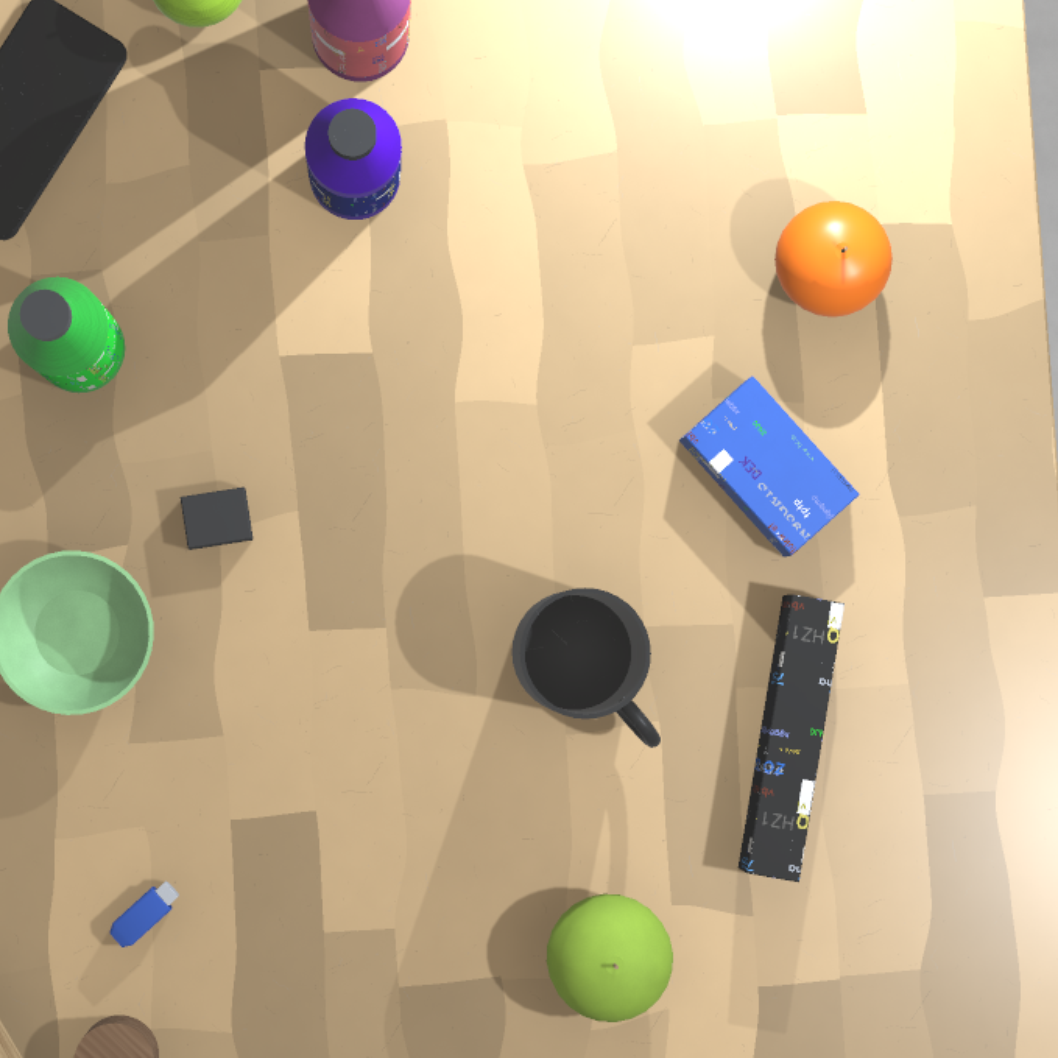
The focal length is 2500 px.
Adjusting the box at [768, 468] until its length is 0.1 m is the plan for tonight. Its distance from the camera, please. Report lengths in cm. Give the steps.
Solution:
True size ≈ 10.5 cm
Endpoints: (715, 407), (822, 526)
Size in the image = √((822 - 715)² + (526 - 407)²) = 160 px
Distance = focal length × true size / size in the image = 2500 × 10.5 / 160 = 164.1 cm
